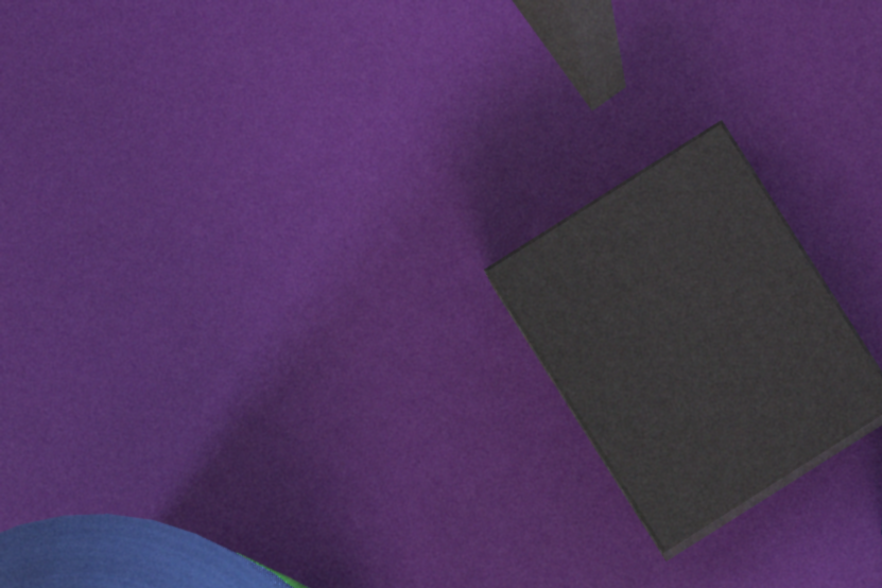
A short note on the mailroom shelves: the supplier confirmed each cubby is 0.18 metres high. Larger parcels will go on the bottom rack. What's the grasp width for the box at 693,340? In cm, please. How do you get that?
Distance ≈ 112.5 cm
Edge pixels: (574, 415), (813, 264)
Apparent size = √((813 − 574)² + (415 − 264)²) = 283 px
Focal length ≈ 5460 px
Physical size = distance × apparent size ÷ focal length = 112.5 × 283 ÷ 5460 = 5.8 cm
